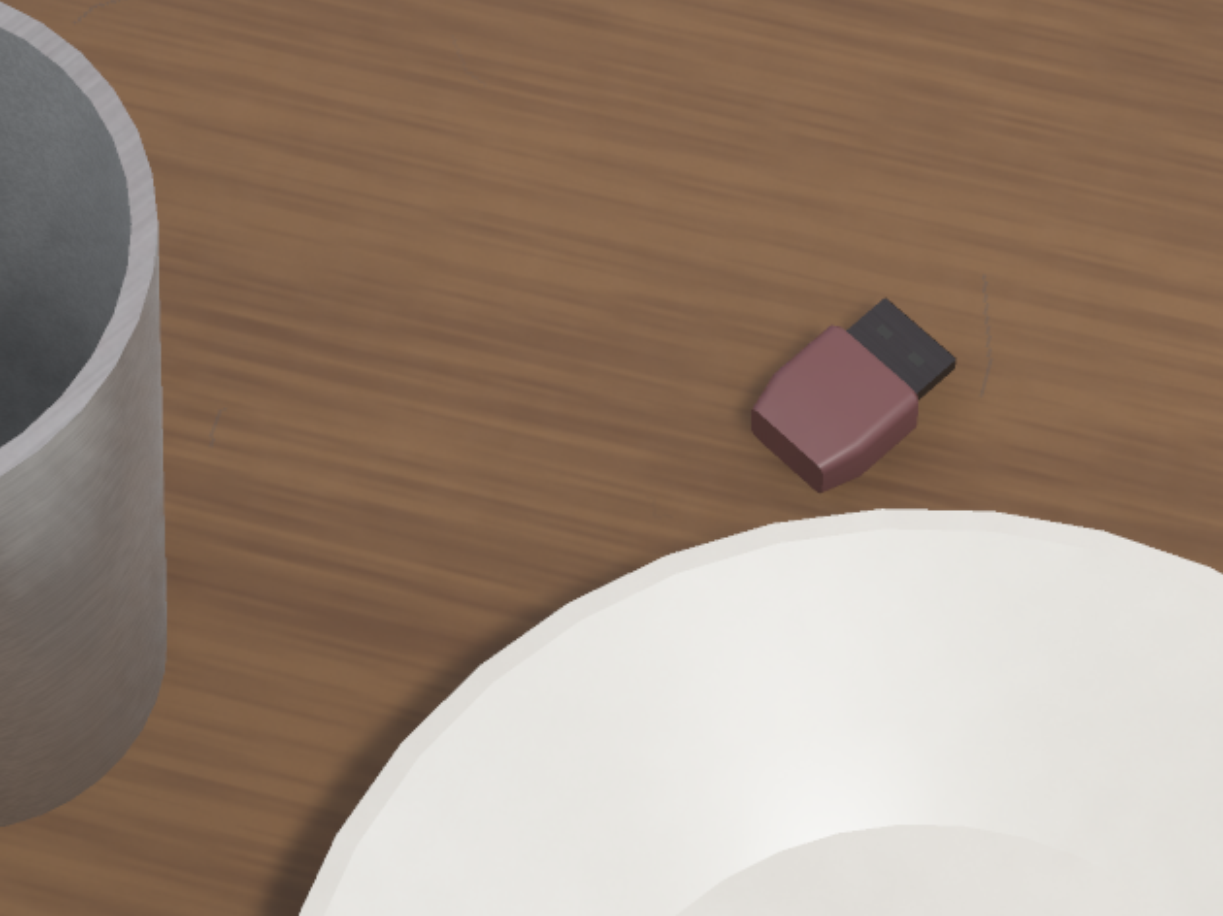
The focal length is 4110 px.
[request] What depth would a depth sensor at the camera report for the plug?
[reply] 57 centimeters
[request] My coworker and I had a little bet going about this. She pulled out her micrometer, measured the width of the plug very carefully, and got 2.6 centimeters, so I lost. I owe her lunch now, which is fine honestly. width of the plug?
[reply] 2.6 centimeters
